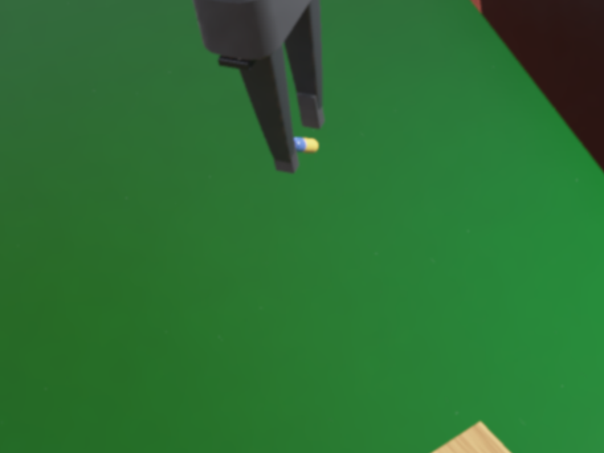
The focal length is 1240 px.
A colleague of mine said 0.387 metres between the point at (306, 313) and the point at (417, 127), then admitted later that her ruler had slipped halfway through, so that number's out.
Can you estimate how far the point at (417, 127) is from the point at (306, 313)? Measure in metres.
0.294

